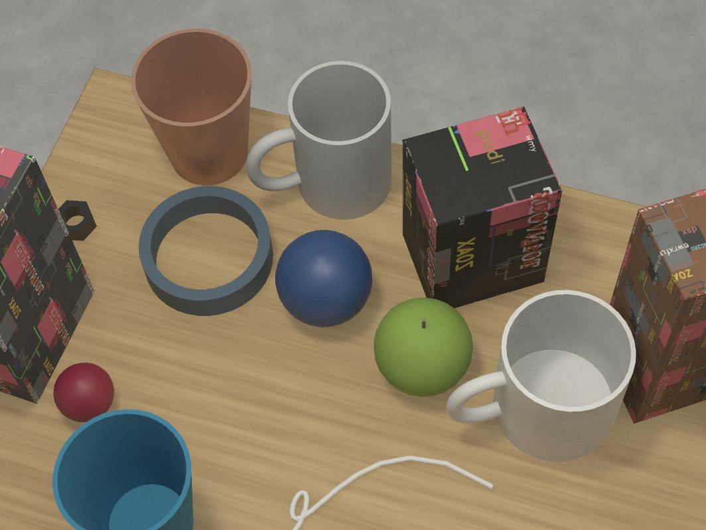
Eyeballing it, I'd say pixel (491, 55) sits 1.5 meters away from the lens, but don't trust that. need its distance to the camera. Approx. 1.923 meters.
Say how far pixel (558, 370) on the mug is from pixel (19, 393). Approx. 0.366 meters.
